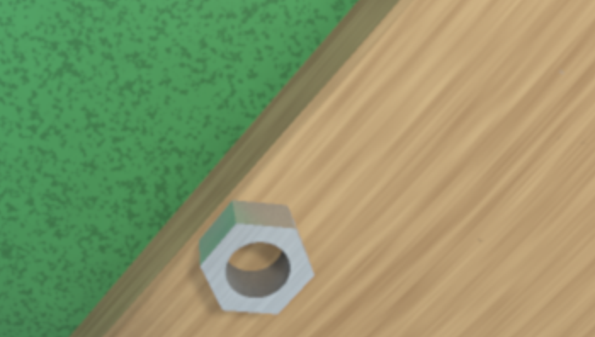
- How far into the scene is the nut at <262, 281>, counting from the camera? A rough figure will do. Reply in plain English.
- Depth: 7 inches.
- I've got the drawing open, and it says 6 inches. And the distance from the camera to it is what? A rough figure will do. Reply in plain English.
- The stated value is 6 inches.
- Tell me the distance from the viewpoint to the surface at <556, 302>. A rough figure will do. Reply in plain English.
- 7 inches from the camera.
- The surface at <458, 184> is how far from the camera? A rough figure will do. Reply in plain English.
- The depth is 6 inches.
